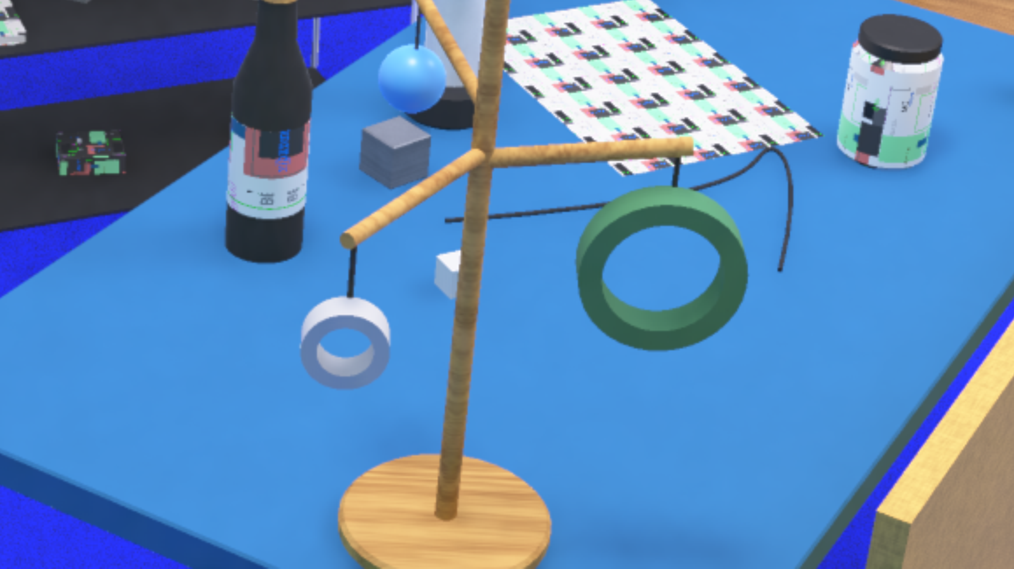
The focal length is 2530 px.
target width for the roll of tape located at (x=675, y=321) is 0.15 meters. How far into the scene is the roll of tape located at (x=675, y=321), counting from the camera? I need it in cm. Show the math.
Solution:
Actual size ≈ 10.5 cm
Edge pixels: (577, 268), (746, 268)
Size in pixels = 746 − 577 = 169 px
Distance from the camera = focal length × actual size / size in pixels = 2530 × 10.5 / 169 = 157.2 cm
